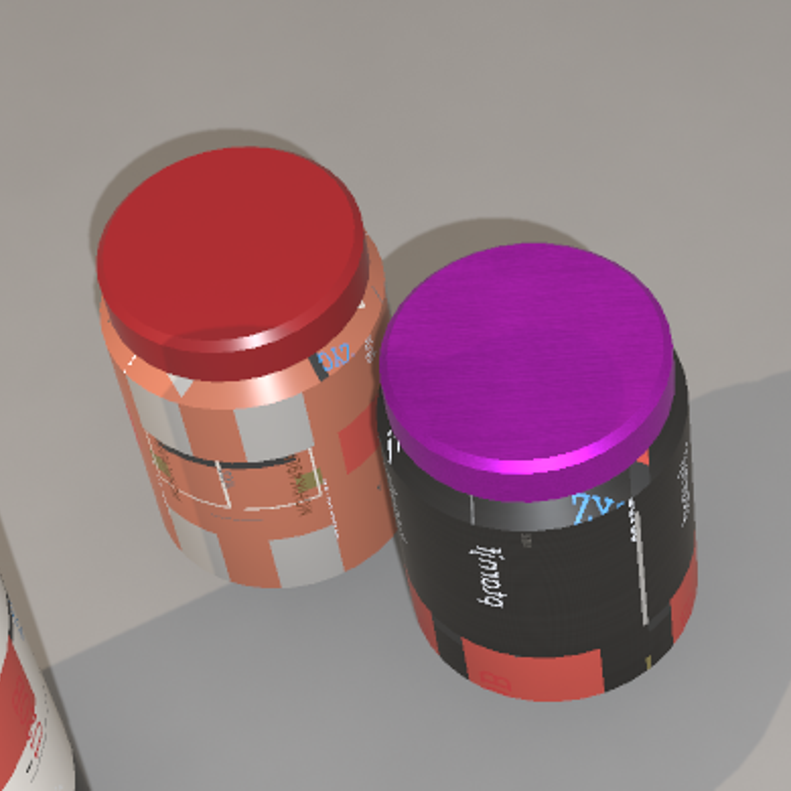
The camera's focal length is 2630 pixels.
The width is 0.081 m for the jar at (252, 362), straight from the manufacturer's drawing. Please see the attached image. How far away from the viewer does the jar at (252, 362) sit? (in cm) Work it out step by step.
True size ≈ 8.1 cm (as stated)
Edges: (121, 392), (381, 345)
Apparent size = √((381 − 121)² + (392 − 345)²) = 264 px
Distance from the camera = focal length × true size ÷ apparent size = 2630 × 8.1 ÷ 264 = 80.7 cm
